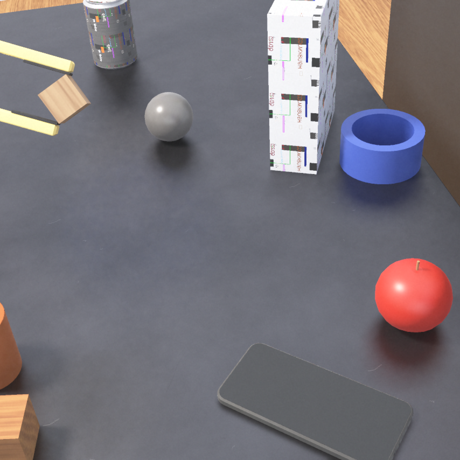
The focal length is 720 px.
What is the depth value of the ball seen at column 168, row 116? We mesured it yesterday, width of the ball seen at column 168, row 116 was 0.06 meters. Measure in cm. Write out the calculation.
Real size = 6.0 cm (your figure)
Opposite edges: (146, 109), (191, 124)
Size in pixels = √((191 - 146)² + (124 - 109)²) = 47 px
Distance from the camera = focal length · real size / size in pixels = 720 · 6.0 / 47 = 91.9 cm
